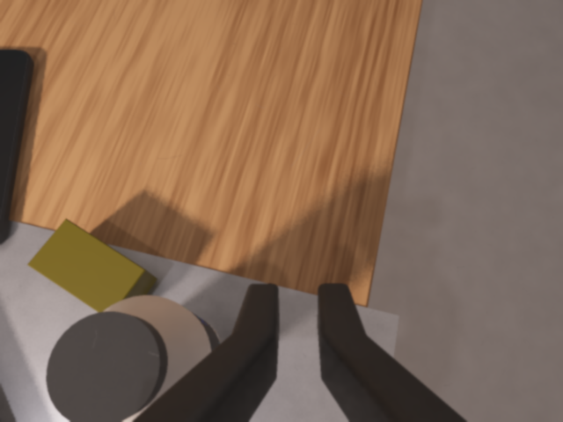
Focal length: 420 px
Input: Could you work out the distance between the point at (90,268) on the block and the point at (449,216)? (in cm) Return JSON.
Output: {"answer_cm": 121.1}
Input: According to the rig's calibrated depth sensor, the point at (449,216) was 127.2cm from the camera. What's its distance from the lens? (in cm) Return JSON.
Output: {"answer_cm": 127.2}
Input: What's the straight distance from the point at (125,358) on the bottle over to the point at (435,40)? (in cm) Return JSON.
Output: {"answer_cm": 162.1}
